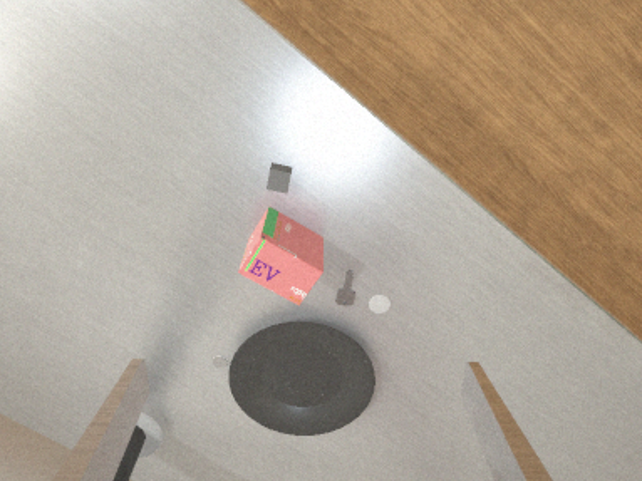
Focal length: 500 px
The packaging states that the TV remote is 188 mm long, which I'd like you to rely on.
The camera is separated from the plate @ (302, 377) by 599 mm.
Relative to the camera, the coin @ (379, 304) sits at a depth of 556 mm.
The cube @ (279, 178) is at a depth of 476 mm.
